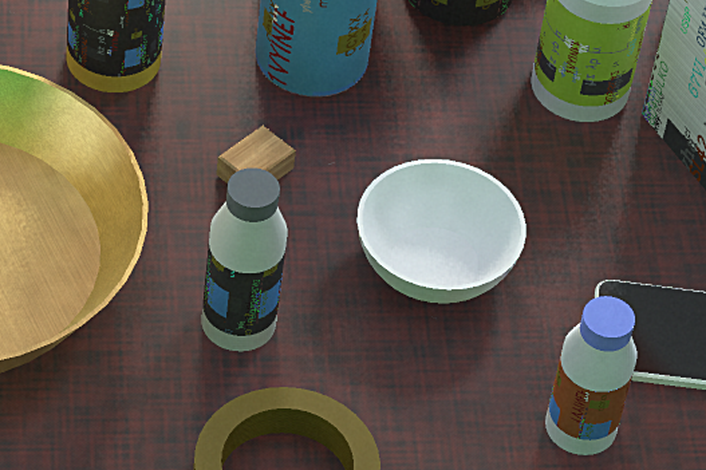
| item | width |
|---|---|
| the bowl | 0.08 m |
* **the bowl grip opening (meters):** 0.08
